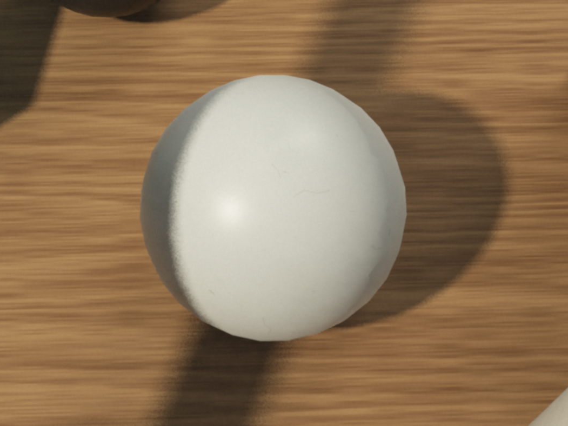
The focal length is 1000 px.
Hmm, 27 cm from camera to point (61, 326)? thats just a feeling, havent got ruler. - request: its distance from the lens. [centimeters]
27.7 cm
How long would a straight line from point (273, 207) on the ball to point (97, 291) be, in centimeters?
8.1 cm
